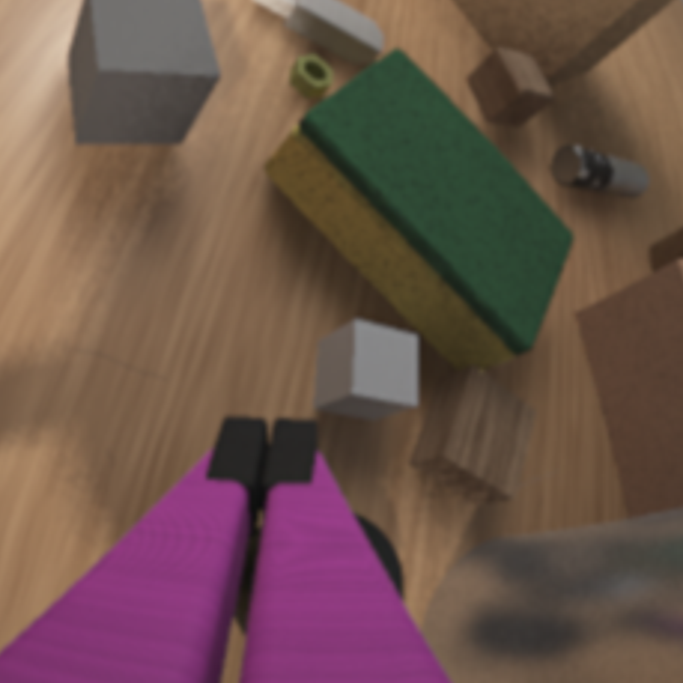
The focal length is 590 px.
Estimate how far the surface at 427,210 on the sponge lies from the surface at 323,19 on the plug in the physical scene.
9 cm
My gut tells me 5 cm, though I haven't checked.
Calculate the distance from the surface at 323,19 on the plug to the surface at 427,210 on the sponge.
9 cm
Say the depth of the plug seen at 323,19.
18 cm
